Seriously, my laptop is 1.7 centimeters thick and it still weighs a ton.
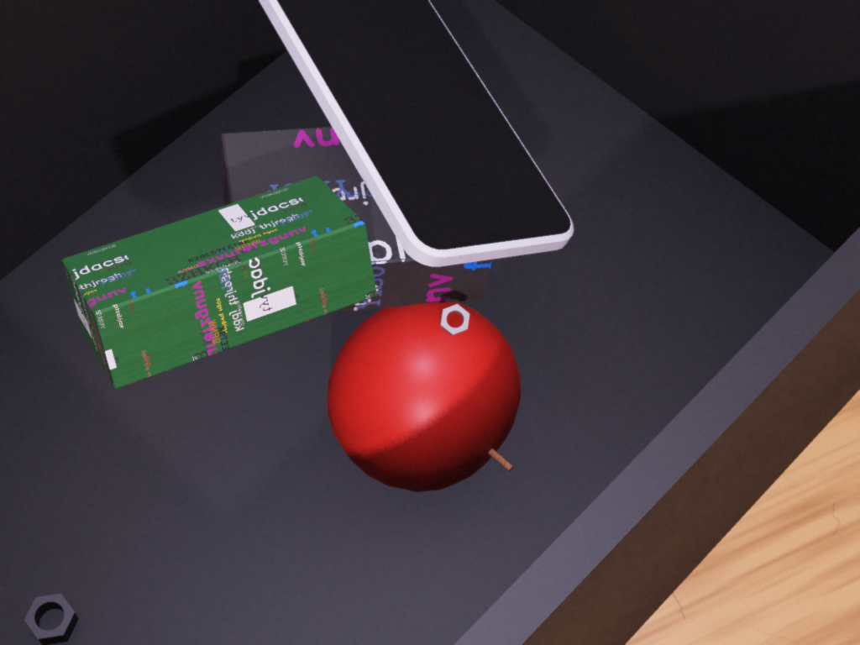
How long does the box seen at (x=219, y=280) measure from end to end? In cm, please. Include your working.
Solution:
Depth ~ 51.9 cm
Edges: (80, 326), (365, 232)
Span in the image = sqrt((365 - 80)**2 + (326 - 232)**2) = 300 px
Focal length ~ 1600 px
True span = depth * span in the image / focal length = 51.9 * 300 / 1600 = 9.7 cm
